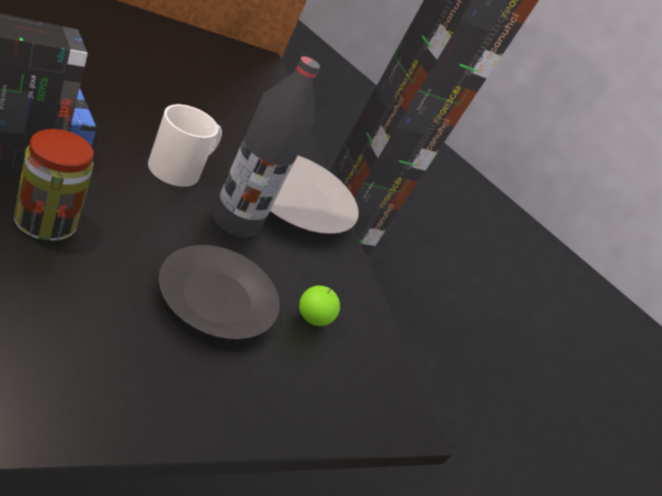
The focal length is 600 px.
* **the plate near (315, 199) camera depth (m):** 1.19
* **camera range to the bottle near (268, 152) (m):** 0.91
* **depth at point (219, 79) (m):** 1.4
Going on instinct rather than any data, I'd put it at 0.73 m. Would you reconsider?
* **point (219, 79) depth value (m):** 1.4
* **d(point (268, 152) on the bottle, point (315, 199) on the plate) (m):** 0.3
